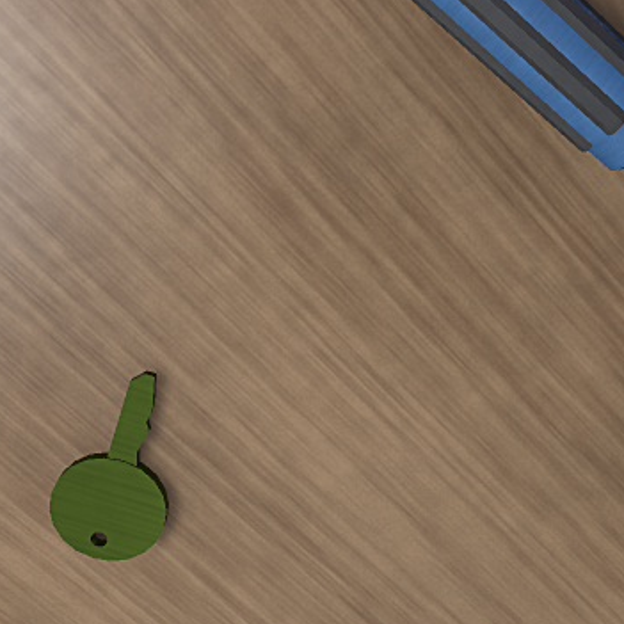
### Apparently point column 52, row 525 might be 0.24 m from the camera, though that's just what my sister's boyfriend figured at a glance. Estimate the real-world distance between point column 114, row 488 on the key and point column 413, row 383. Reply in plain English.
Approximately 0.073 m.

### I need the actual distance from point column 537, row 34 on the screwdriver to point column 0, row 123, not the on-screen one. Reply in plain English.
They're about 0.108 m apart.

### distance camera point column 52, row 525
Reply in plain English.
About 0.201 m.

